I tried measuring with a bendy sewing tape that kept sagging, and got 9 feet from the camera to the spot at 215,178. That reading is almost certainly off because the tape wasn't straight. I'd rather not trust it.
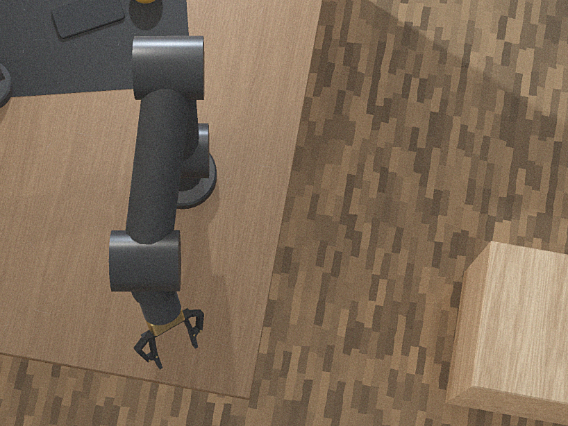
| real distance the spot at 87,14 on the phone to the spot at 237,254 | 2 feet. |
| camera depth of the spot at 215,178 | 8 feet. |
